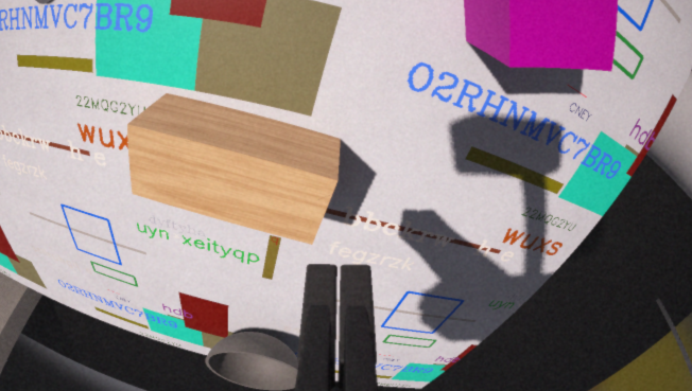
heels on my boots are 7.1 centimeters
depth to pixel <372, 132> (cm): 14.9
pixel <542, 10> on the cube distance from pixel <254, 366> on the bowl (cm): 33.7
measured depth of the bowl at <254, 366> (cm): 28.1
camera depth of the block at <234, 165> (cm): 11.9
